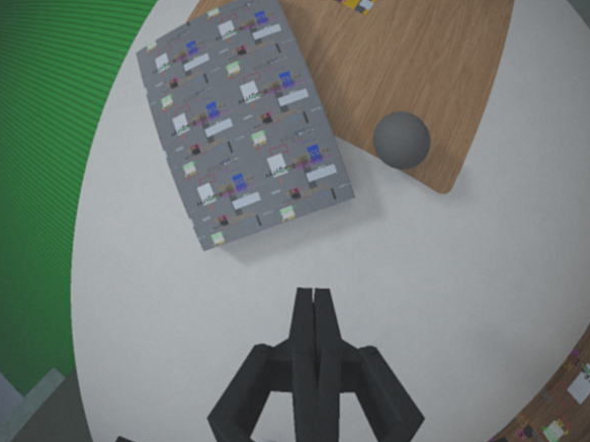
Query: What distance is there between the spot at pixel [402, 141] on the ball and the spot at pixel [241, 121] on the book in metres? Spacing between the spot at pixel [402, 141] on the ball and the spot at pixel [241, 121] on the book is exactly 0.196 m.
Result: 0.196 m
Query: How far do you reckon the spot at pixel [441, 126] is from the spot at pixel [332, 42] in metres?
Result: 0.2 m
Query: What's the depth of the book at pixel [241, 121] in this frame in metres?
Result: 0.314 m
